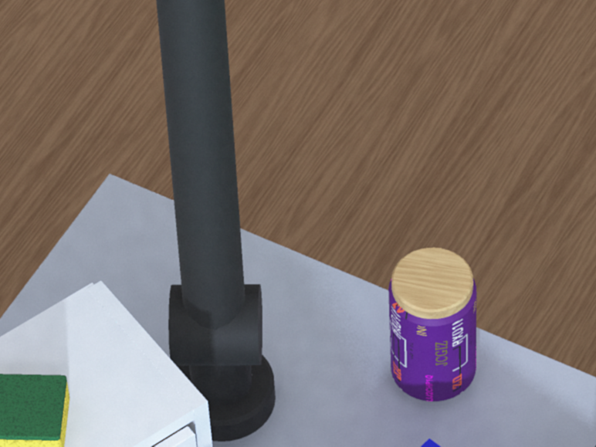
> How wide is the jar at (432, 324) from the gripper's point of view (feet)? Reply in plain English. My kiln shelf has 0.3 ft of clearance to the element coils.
The jar at (432, 324) measures 0.3 ft across.
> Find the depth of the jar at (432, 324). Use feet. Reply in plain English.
The range from the camera to the jar at (432, 324) is 10.1 ft.
